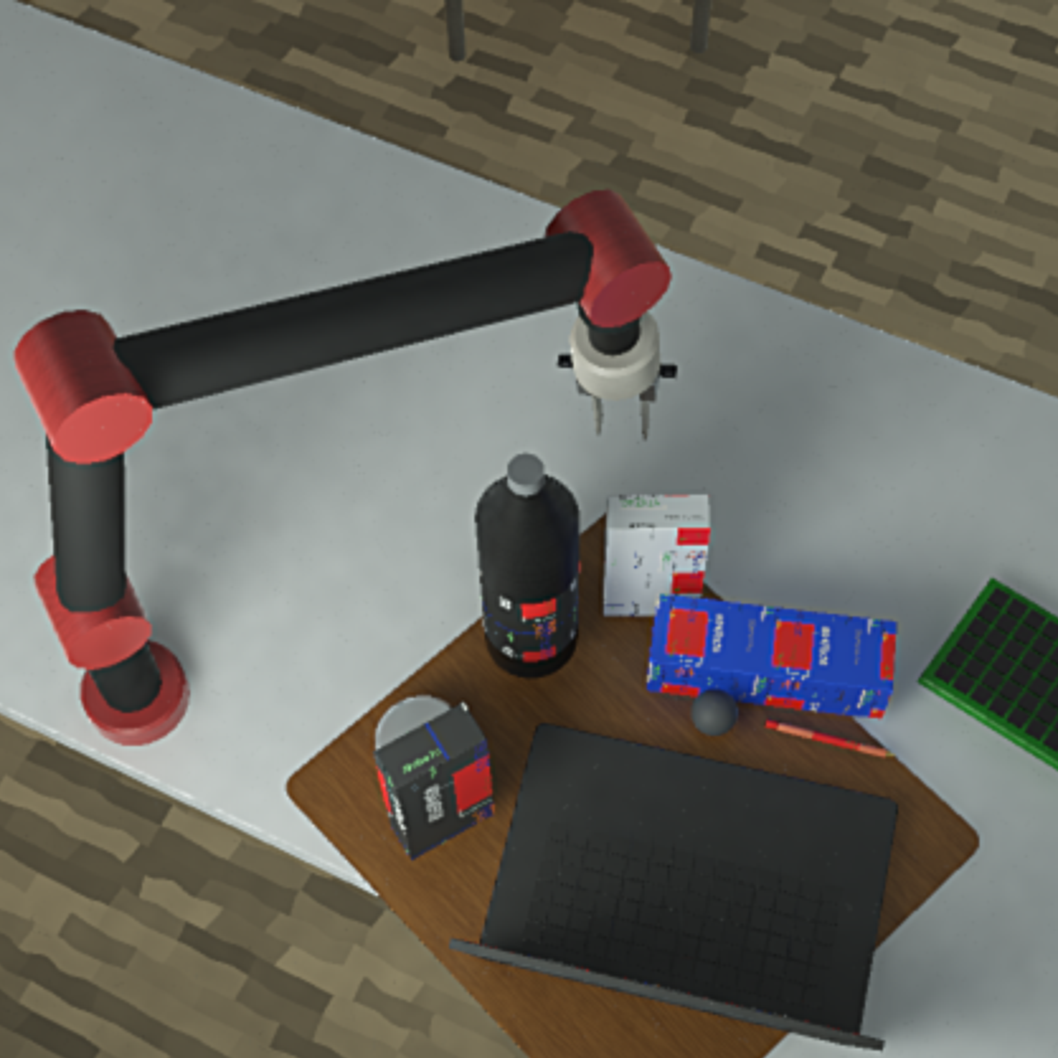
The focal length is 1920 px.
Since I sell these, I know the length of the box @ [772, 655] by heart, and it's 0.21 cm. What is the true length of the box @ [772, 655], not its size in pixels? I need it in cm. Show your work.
0.21 cm can't be right, so I'll go by the picture.
Depth ≈ 172.7 cm
Endpoints: (652, 642), (891, 670)
Apparent size = √((891 − 652)² + (670 − 642)²) = 241 px
Actual size = depth × apparent size / focal length = 172.7 × 241 / 1920 = 21.7 cm
